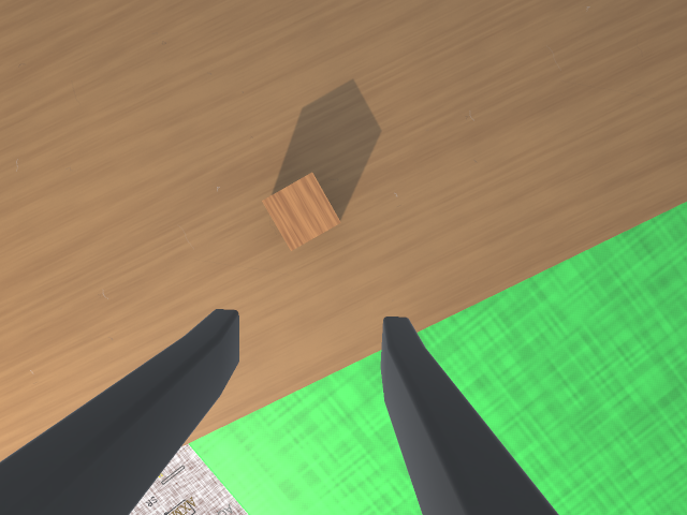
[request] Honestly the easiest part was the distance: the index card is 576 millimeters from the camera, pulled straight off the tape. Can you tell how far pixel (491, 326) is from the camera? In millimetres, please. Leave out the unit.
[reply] 341
